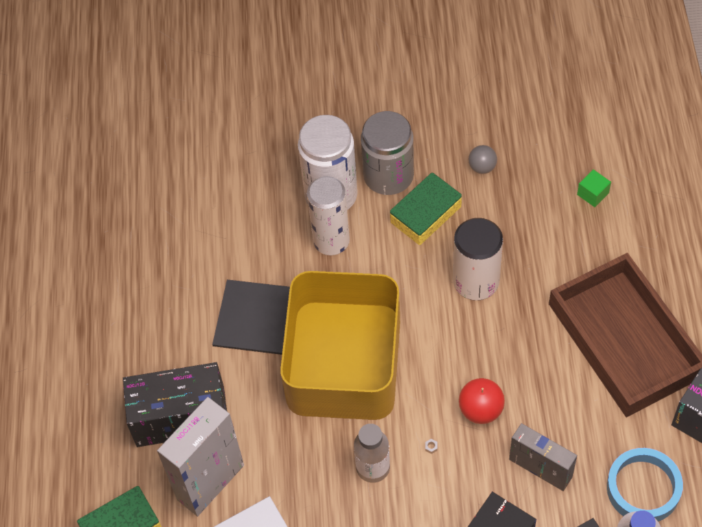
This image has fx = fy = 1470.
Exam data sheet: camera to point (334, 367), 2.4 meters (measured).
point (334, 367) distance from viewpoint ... 2.4 meters
